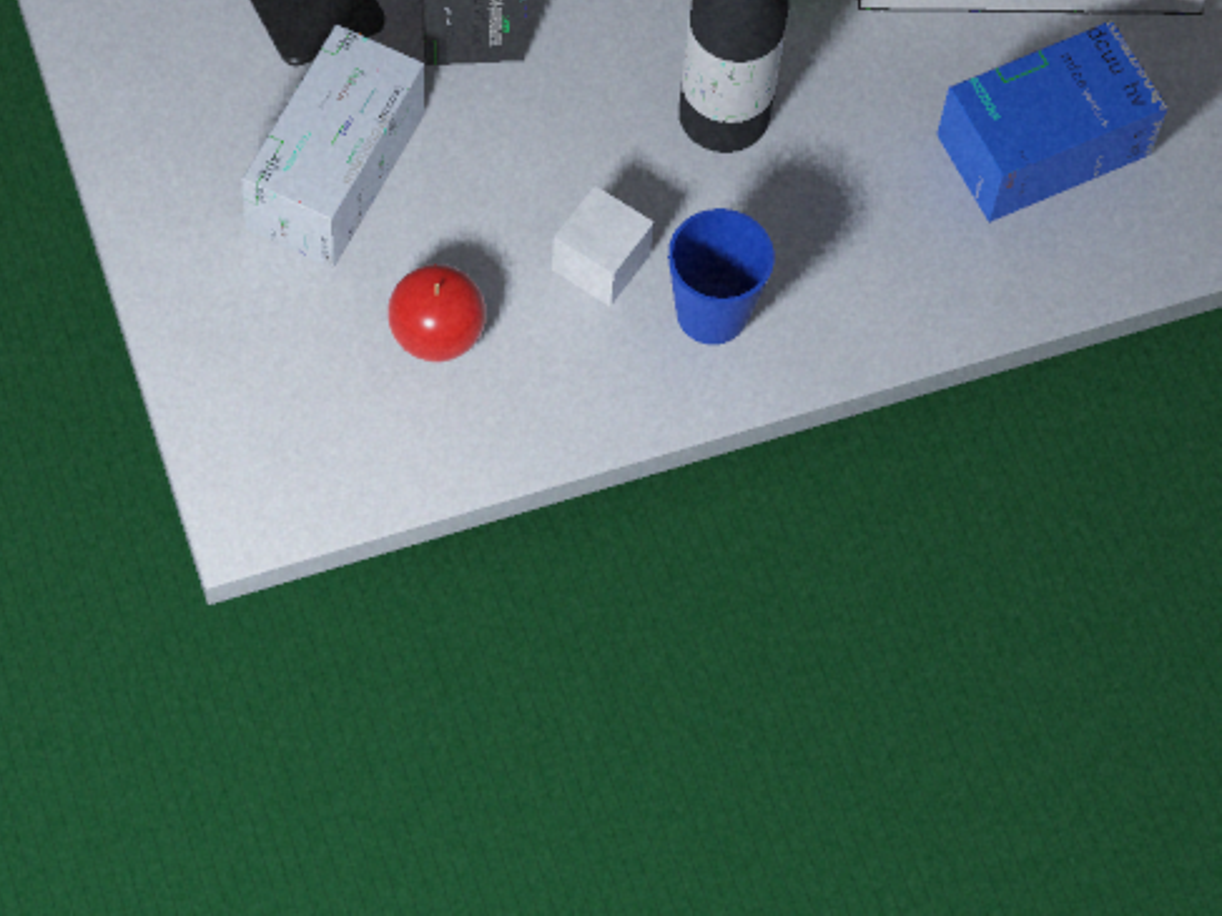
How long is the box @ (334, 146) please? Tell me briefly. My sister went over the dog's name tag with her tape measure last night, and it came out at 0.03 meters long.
It's about 0.14 meters long.
